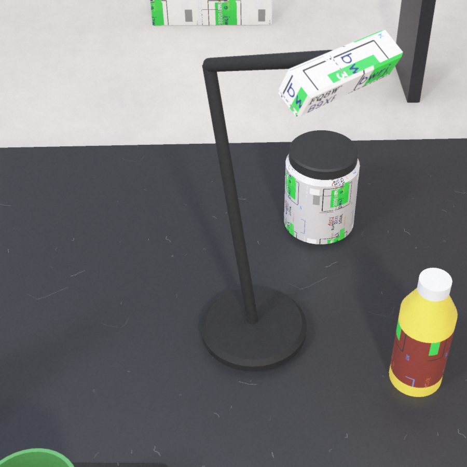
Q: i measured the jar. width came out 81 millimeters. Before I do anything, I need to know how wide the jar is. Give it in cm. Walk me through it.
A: Physical size ≈ 8.1 cm (from the question)
Answer: 8.1 cm
